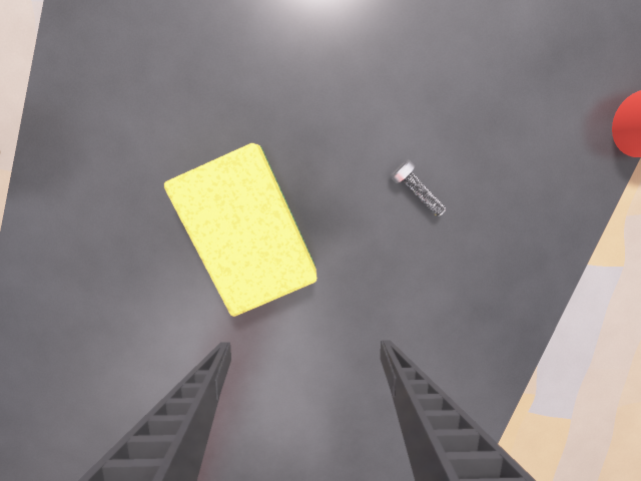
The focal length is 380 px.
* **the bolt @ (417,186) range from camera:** 9.1 inches
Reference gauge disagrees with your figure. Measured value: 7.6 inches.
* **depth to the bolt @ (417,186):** 7.6 inches
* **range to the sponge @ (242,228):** 7.1 inches
